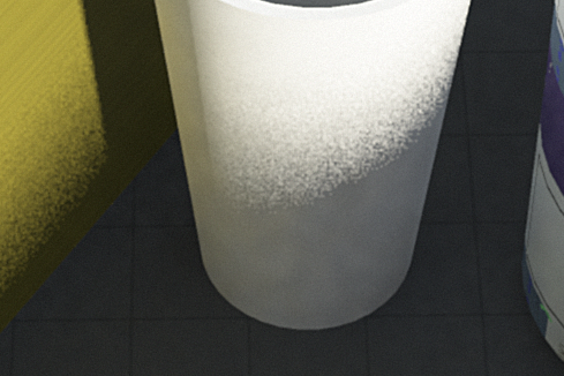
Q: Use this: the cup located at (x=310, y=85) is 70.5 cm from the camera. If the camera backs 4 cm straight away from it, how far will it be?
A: 74.5 cm
